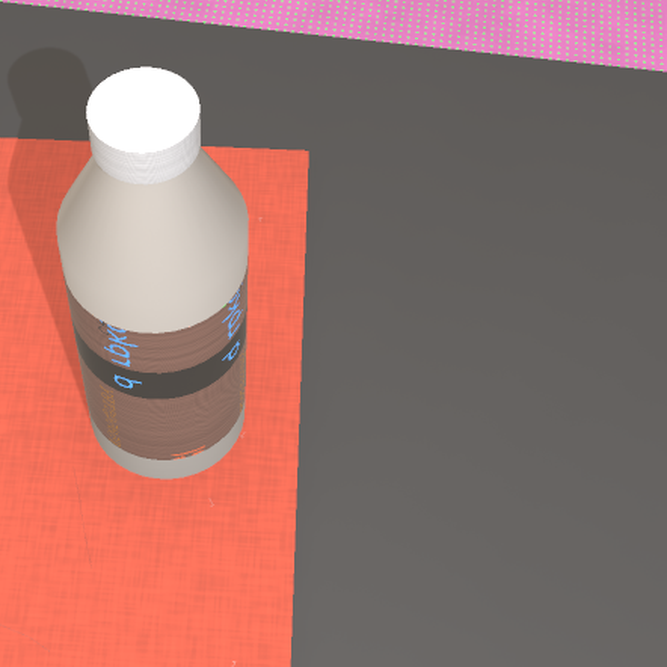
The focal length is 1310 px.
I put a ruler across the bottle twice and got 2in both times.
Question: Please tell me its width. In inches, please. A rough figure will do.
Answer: 2in

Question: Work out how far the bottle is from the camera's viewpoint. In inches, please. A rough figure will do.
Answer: ~14in

